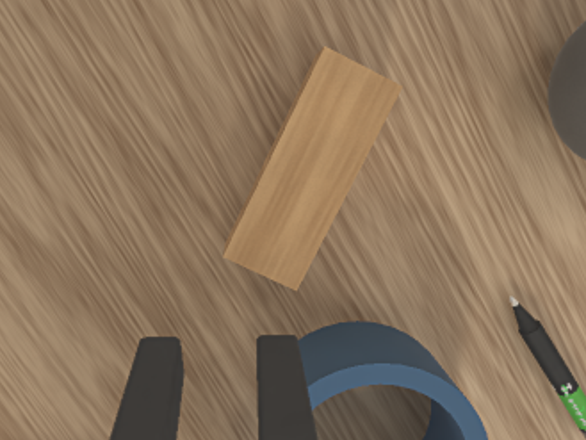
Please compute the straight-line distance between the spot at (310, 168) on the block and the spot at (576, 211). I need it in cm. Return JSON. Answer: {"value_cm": 12.8}
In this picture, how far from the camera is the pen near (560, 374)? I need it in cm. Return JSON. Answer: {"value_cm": 27.1}
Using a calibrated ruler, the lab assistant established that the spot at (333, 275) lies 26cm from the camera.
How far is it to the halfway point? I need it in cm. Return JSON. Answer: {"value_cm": 13}
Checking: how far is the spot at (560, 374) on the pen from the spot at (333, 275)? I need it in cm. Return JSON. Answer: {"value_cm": 11.3}
